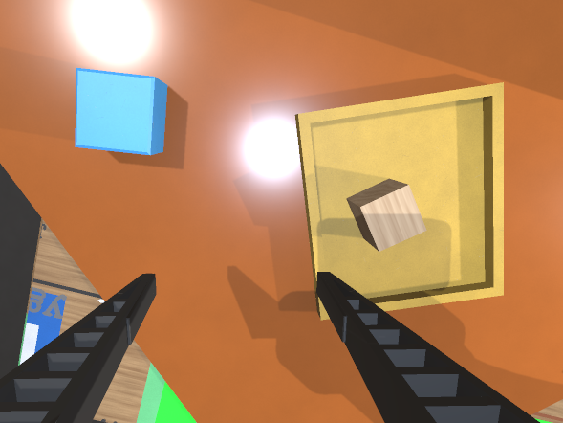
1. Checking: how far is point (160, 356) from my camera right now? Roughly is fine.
~27 centimetres
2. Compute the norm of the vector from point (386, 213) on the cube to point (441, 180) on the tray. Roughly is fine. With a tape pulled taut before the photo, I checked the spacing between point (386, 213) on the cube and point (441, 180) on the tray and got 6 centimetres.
6 centimetres
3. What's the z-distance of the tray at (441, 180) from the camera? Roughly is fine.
~28 centimetres
